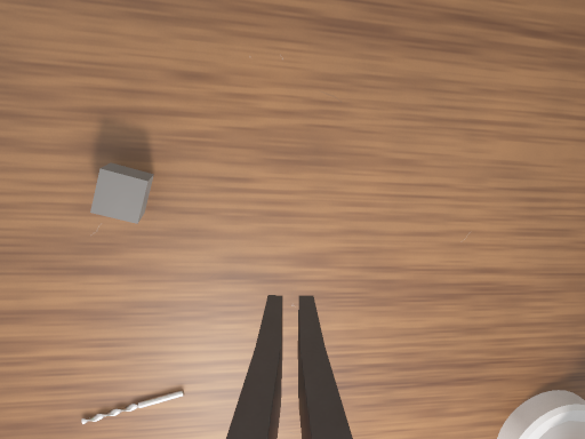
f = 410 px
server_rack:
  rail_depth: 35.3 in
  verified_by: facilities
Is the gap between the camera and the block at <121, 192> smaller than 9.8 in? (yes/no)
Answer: yes
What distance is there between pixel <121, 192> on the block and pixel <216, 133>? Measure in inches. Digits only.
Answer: 2.4
